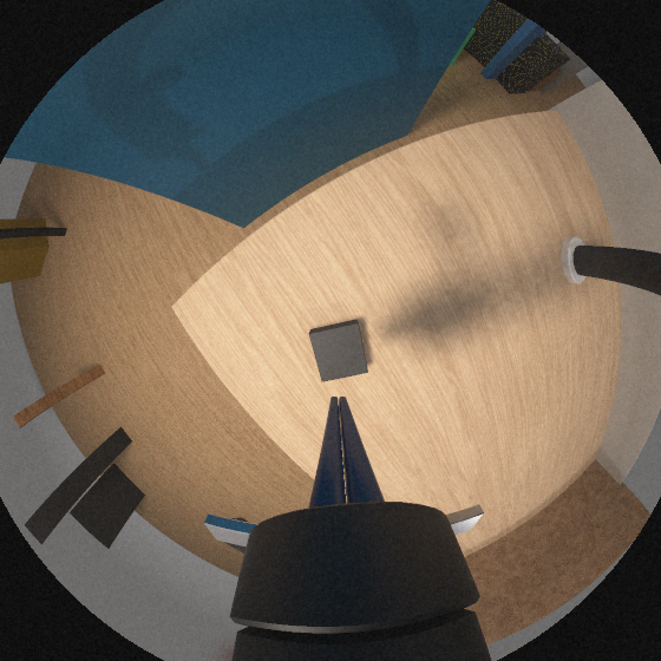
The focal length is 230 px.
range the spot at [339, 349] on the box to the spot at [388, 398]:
11.4 centimeters.
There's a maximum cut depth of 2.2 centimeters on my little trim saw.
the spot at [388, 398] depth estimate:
31.9 centimeters.
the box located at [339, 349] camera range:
27.8 centimeters.
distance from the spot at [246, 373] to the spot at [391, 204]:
30.3 centimeters.
